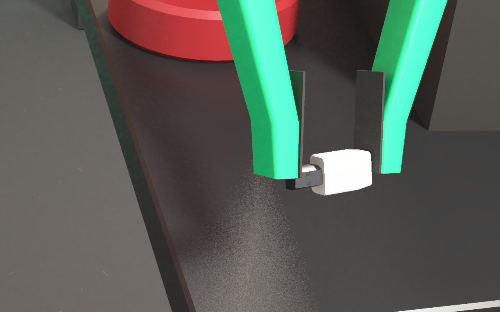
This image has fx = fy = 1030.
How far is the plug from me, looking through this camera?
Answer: 38.1 cm
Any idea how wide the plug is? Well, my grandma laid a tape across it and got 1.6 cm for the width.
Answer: 1.6 cm
